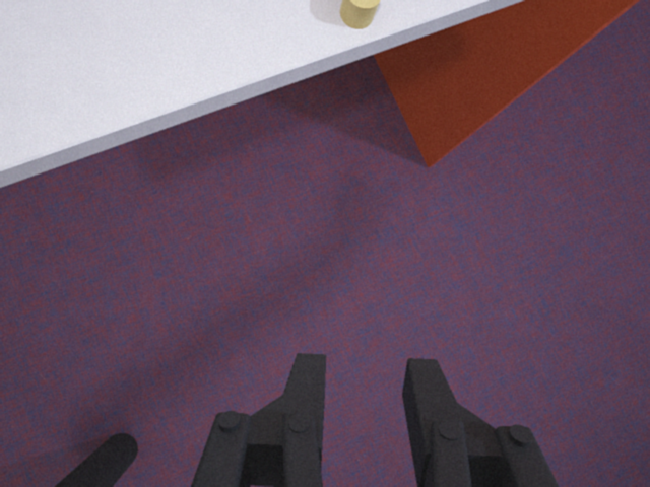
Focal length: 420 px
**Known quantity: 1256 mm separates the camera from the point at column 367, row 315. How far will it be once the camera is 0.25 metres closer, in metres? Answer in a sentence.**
Going by the figure you gave, it's 1.006 metres.

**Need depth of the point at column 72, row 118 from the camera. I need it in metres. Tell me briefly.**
Depth: 0.344 metres.

